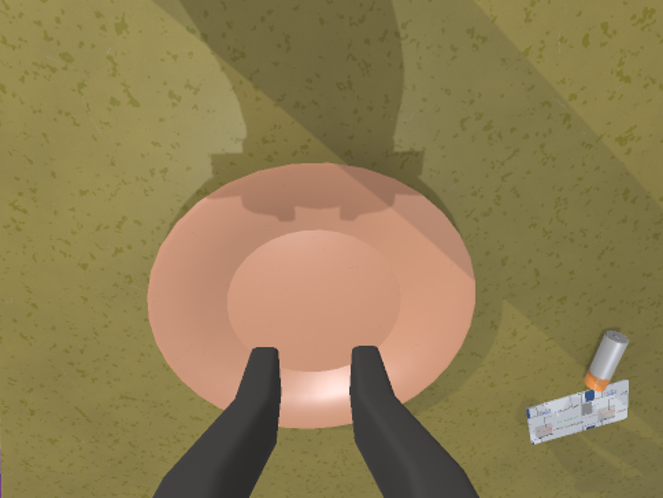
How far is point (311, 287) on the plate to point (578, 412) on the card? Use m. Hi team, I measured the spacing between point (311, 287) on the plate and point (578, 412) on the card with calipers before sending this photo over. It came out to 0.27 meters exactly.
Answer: 0.27
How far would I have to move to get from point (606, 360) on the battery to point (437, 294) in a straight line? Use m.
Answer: 0.153
